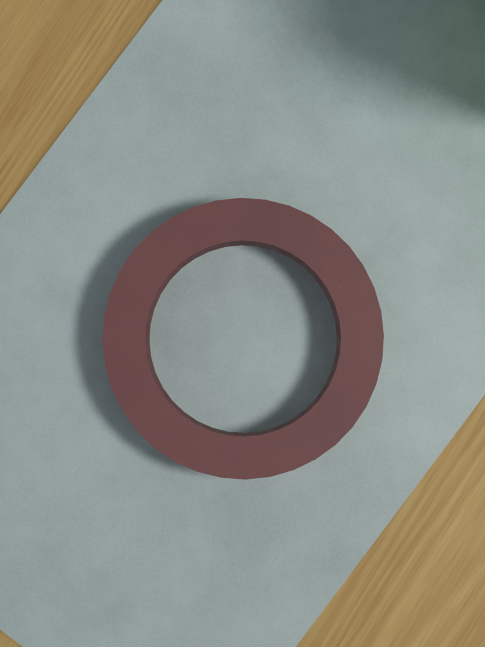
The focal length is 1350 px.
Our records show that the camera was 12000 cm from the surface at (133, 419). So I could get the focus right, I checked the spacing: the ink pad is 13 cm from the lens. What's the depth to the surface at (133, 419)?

It looks closer to 52.1 cm, so I'd double-check that 12000 cm.

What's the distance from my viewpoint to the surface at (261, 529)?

54.4 cm

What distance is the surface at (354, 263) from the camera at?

52.2 cm

